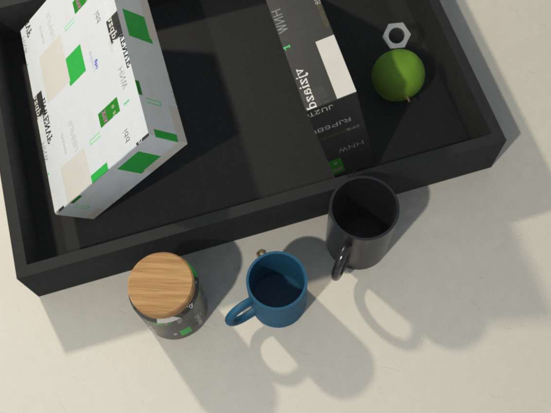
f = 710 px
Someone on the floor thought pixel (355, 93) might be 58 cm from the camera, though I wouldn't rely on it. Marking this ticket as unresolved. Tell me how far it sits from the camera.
74.2 cm.
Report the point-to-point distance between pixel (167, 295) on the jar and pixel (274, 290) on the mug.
15.7 cm.
